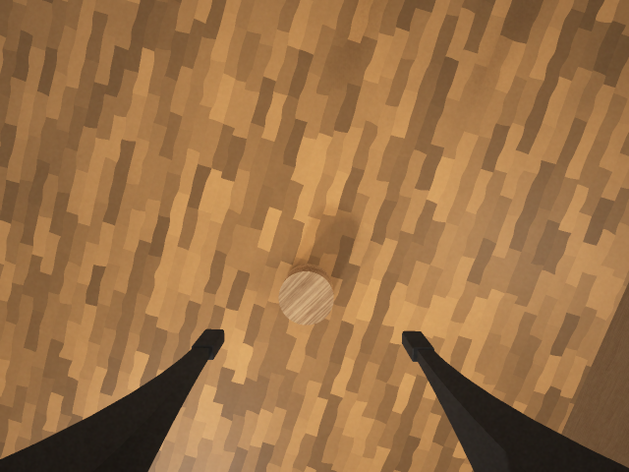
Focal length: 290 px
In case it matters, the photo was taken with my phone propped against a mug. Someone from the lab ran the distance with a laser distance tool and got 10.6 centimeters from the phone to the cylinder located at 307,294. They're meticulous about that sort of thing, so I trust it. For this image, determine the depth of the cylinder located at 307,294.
10.6 centimeters
